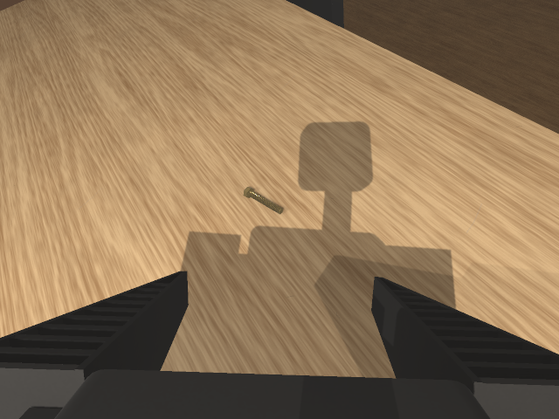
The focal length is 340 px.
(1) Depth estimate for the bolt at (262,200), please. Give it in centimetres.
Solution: Approx. 26 centimeters
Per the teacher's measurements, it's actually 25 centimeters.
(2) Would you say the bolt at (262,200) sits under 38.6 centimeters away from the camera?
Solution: Yes
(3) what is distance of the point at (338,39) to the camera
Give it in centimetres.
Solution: Approx. 36 centimeters
